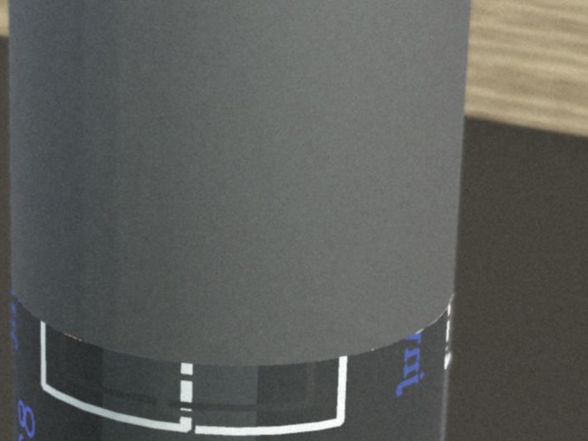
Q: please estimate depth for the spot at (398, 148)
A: approximately 15.5 inches
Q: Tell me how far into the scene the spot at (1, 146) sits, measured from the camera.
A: approximately 123.7 inches
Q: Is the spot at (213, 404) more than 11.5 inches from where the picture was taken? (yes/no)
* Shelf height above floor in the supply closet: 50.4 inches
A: yes
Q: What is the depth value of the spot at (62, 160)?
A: approximately 15.6 inches
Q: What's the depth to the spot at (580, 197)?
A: approximately 118.5 inches
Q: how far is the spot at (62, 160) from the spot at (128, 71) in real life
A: approximately 1 inch
